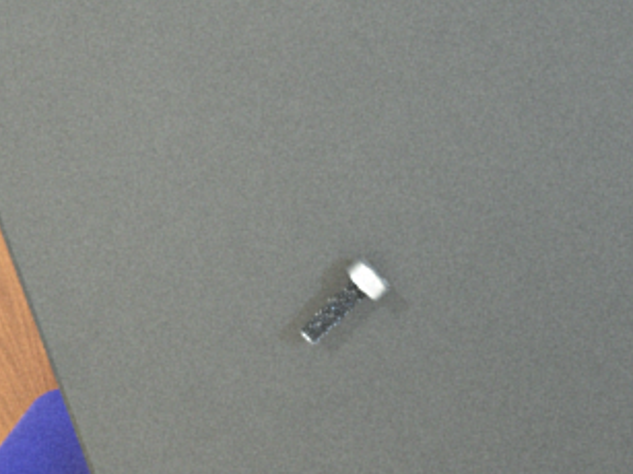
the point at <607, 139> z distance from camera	26 cm
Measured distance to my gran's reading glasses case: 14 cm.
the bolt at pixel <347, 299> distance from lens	26 cm
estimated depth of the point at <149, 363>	26 cm
